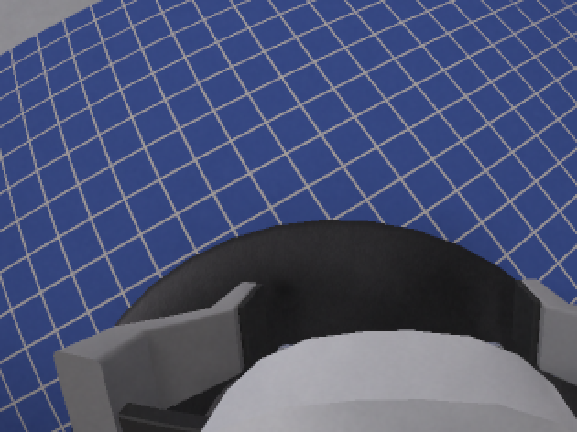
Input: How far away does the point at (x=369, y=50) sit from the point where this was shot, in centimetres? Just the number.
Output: 24.9
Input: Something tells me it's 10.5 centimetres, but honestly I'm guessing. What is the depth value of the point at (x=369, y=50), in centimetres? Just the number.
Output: 24.9
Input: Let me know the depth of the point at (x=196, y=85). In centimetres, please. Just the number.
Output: 24.5
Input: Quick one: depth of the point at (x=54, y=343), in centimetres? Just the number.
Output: 20.5
